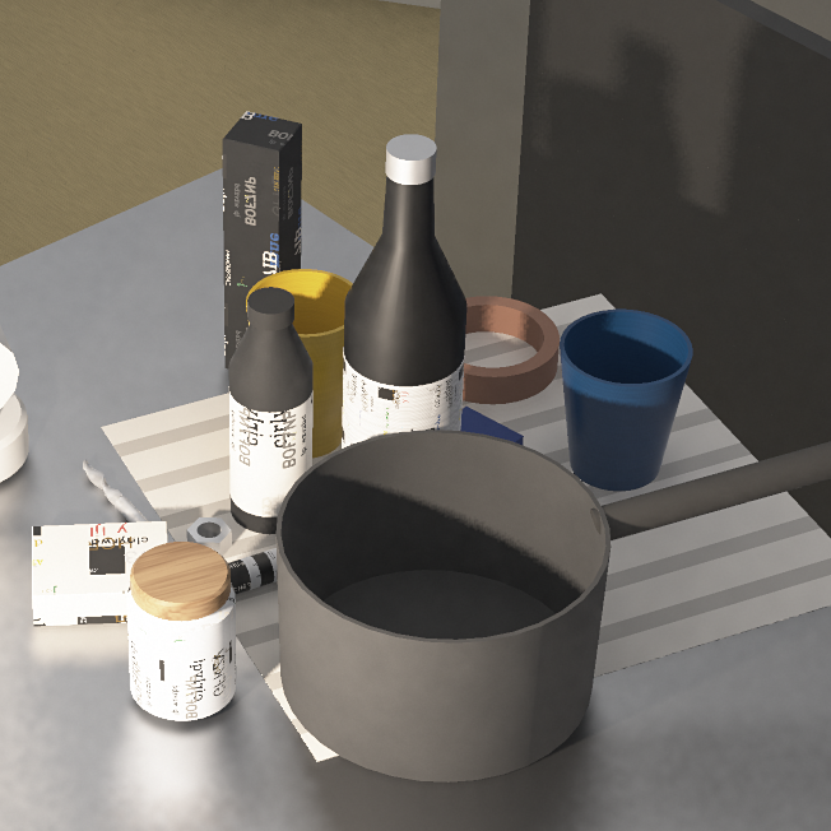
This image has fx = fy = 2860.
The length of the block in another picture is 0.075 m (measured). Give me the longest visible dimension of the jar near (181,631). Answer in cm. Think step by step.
Depth ≈ 174.9 cm
Edge pixels: (180, 542), (180, 720)
Span in the image = 720 - 542 = 178 px
Actual span = depth * span in the image / focal length = 174.9 * 178 / 2860 = 10.9 cm
